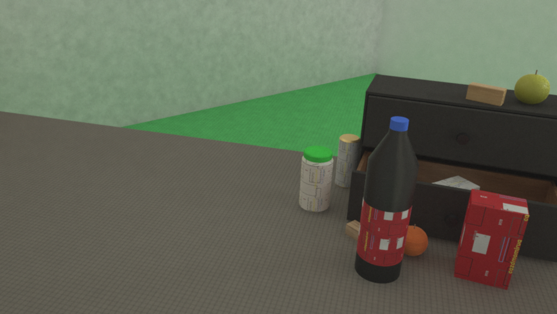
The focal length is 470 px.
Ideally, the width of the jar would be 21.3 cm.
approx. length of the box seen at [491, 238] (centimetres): 17.4
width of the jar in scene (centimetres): 6.9
